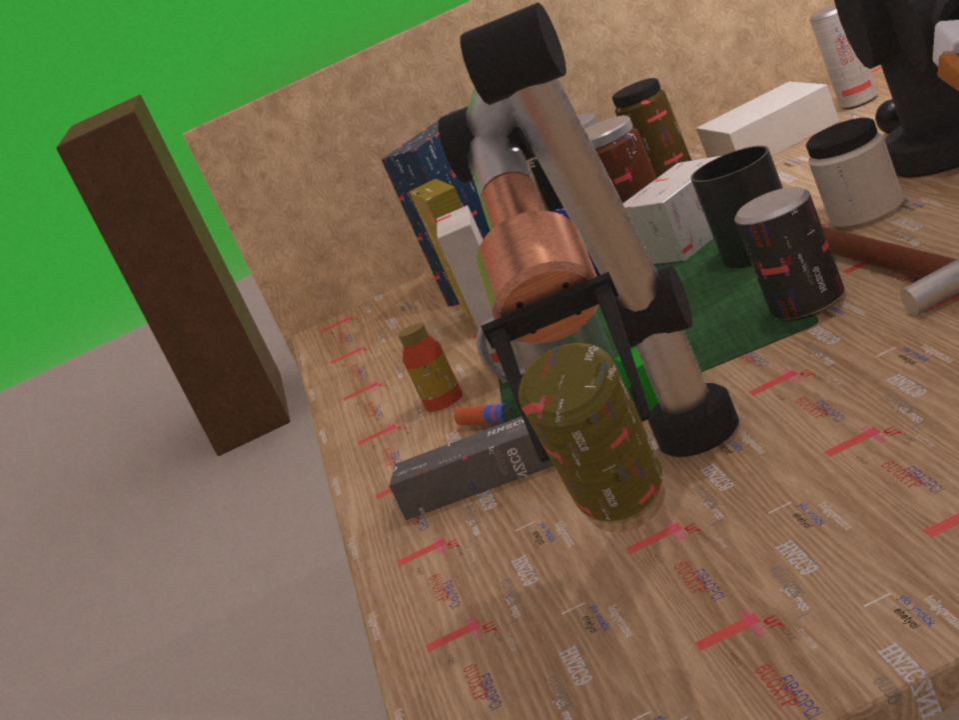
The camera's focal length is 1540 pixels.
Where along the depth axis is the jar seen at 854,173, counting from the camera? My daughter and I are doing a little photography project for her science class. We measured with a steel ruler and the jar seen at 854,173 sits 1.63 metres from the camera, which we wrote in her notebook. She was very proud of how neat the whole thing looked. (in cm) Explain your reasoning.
Depth ≈ 163.0 cm, as given
So the depth is 163.0 cm.
